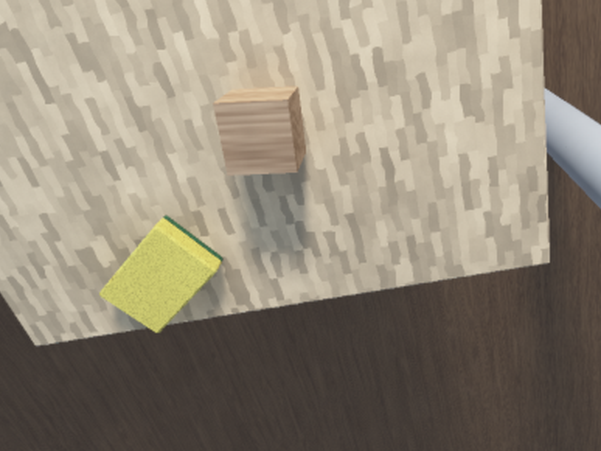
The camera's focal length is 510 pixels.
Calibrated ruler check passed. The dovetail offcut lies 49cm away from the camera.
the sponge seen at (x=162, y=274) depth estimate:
48cm
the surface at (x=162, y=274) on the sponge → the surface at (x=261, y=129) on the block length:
18cm
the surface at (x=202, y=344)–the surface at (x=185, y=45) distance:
122cm
